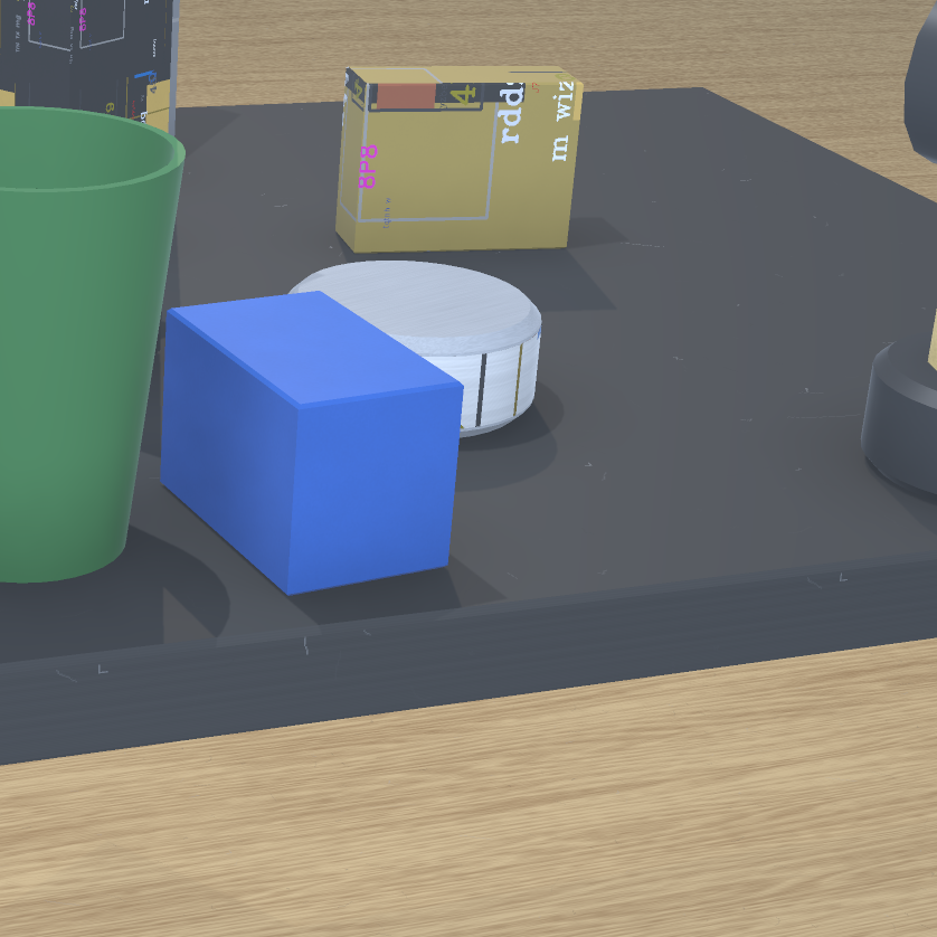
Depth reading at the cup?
60.3 centimeters from the camera.
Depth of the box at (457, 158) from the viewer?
92.2 centimeters or so.
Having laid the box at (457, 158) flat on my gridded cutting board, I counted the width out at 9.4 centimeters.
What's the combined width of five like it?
It works out to 47 centimeters.
